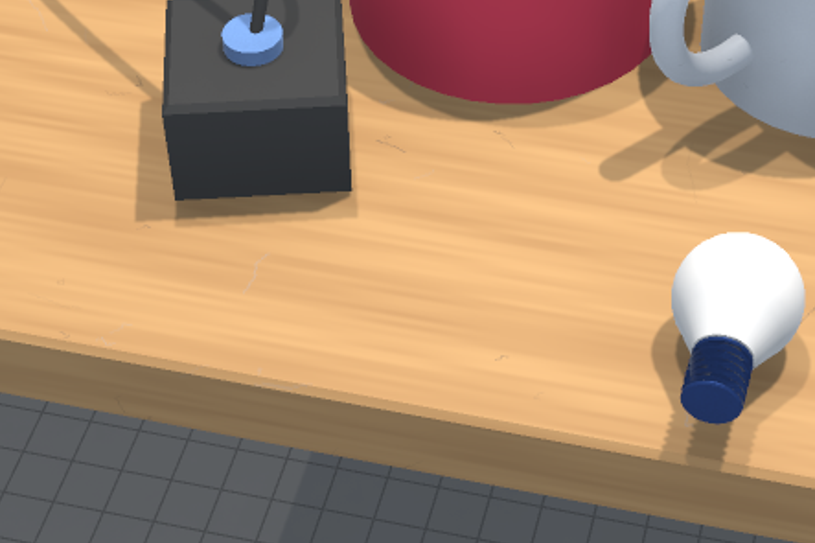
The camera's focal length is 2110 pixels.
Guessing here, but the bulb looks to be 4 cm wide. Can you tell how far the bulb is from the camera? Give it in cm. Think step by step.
Physical span ≈ 3.1 cm
Endpoints: (681, 332), (799, 320)
Span in pixels = √((799 − 681)² + (332 − 320)²) = 119 px
Depth = focal length × physical span / span in pixels = 2110 × 3.1 / 119 = 55.0 cm
